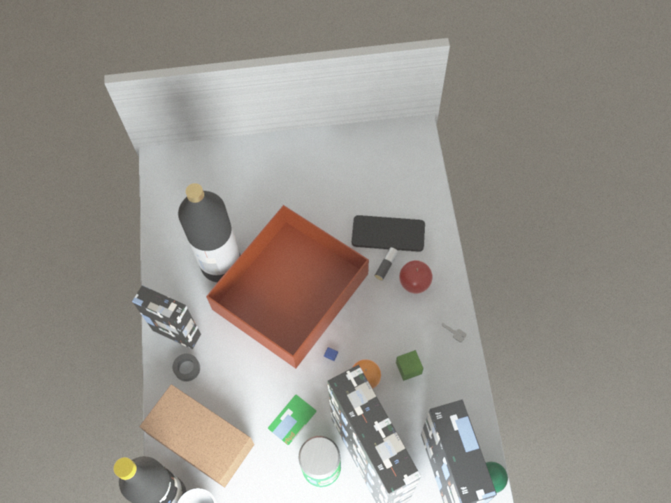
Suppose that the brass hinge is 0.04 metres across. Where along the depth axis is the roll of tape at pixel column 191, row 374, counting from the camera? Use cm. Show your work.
True size ≈ 5.4 cm
Edges: (172, 367), (200, 367)
Apparent size = 200 - 172 = 28 px
Focal length ≈ 800 px
Distance from the camera = focal length * true size / apparent size = 800 * 5.4 / 28 = 154.3 cm
